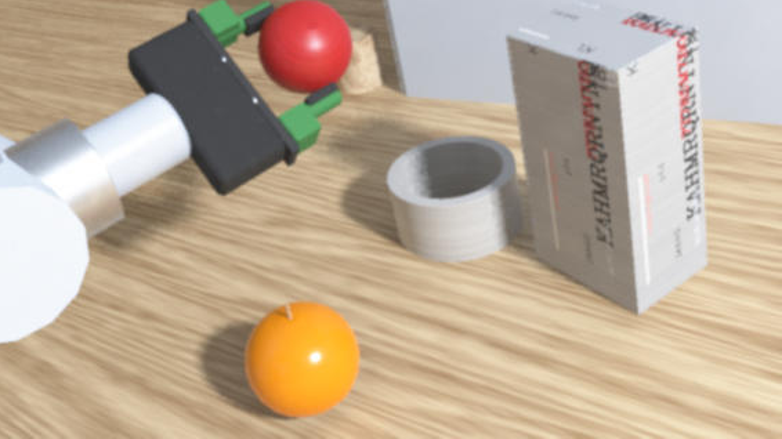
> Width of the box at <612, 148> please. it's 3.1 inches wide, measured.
3.1 inches
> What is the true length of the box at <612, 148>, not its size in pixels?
roughly 5.4 inches
